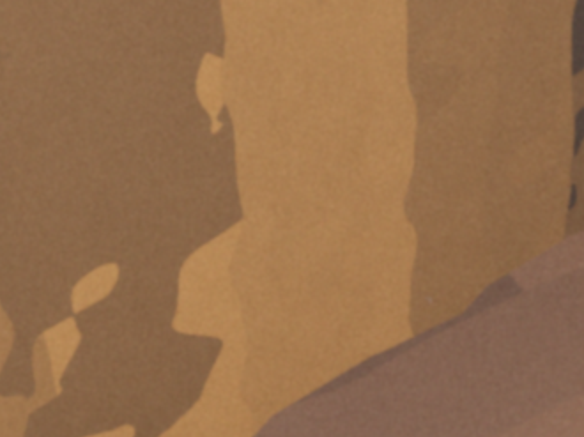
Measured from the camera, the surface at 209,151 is 18.6in away.
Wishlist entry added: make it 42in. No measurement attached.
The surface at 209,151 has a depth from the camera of 18.6in.
